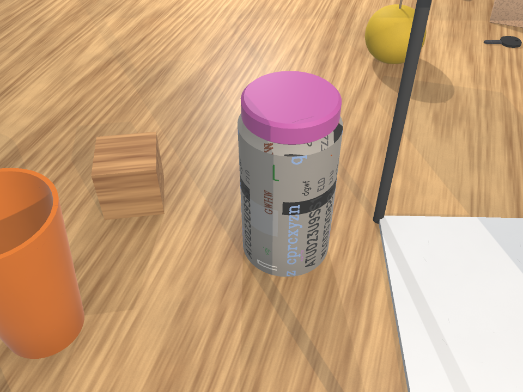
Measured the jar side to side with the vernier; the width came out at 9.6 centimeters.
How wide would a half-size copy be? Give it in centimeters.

4.8 centimeters

